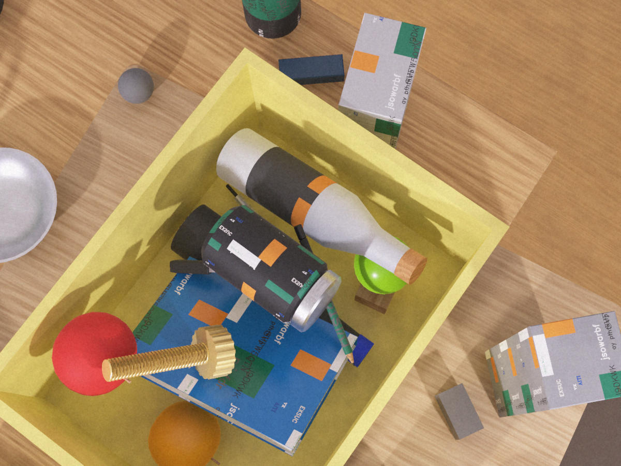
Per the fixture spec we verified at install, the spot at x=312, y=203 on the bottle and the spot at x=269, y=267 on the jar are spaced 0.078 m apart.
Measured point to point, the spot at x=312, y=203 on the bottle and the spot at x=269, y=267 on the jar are 0.078 m apart.
